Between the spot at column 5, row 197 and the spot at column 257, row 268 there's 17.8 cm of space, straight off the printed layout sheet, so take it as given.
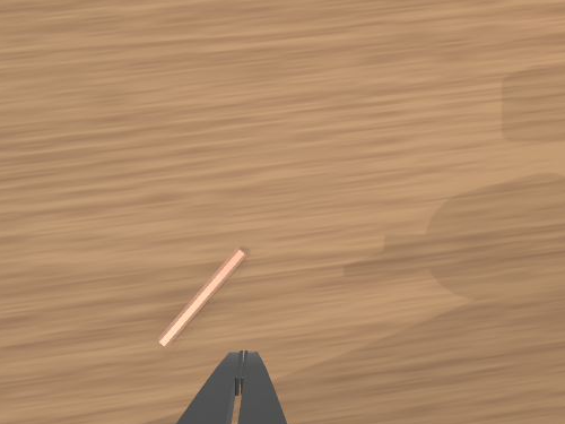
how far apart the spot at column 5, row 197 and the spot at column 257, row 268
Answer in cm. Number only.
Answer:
17.8
